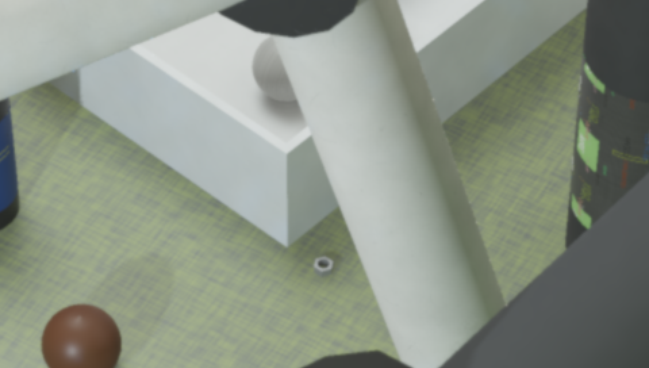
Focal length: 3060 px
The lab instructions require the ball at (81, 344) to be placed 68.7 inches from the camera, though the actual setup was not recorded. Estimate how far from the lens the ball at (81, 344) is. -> 62.9 inches
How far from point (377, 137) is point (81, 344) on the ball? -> 15.6 inches
